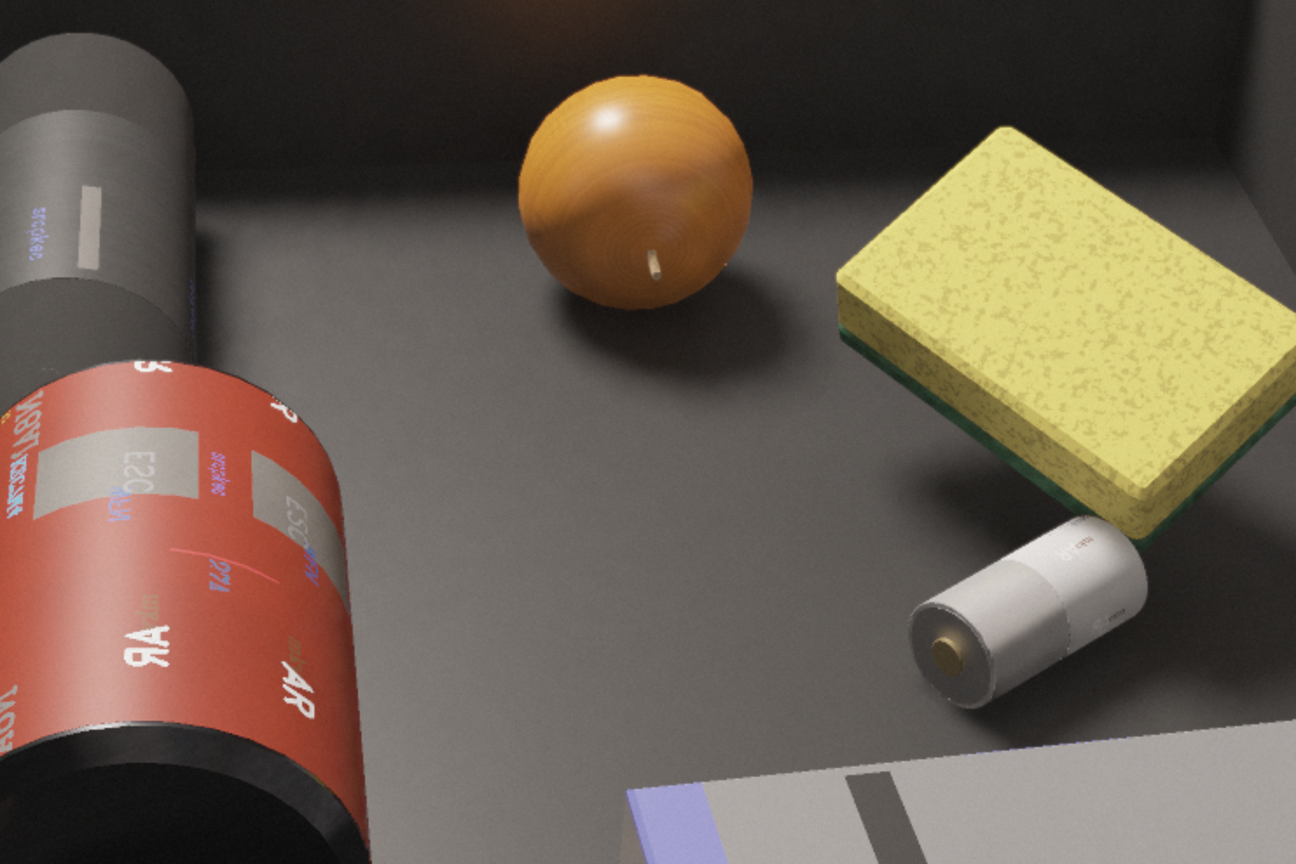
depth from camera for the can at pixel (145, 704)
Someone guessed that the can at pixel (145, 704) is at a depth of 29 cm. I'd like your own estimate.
About 38 cm
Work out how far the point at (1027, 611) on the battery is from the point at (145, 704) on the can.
About 24 cm
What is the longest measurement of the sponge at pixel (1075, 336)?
About 10 cm
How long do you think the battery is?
About 6 cm
